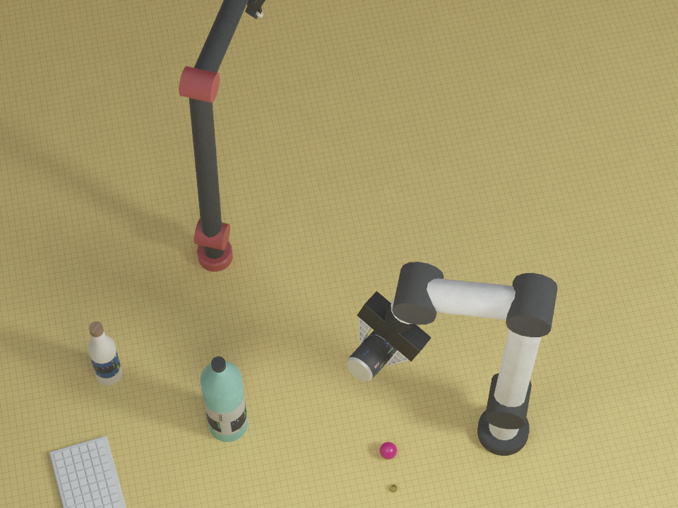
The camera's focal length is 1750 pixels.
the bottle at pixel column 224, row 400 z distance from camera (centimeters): 369
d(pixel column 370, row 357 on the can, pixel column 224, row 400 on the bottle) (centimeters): 33
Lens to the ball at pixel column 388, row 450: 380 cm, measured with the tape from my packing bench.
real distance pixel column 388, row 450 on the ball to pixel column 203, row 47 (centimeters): 96
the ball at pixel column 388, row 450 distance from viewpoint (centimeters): 380
